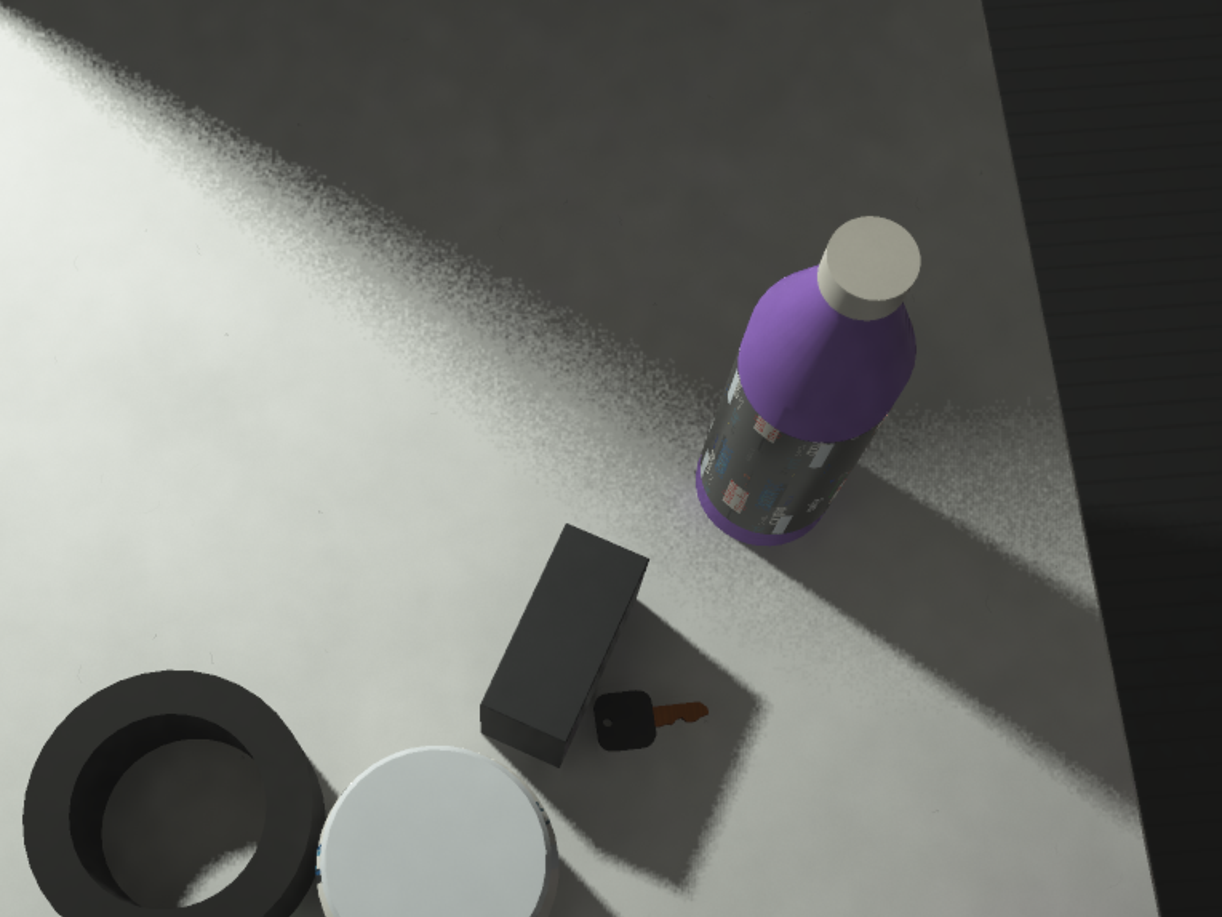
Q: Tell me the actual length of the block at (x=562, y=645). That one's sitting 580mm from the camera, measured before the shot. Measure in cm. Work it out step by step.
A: Depth = 58.0 cm (from the question)
Edge pixels: (514, 748), (608, 541)
Size in the image = √((608 - 514)² + (748 - 541)²) = 227 px
Focal length ≈ 1430 px
Physical size = depth · size in the image / focal length = 58.0 · 227 / 1430 = 9.2 cm
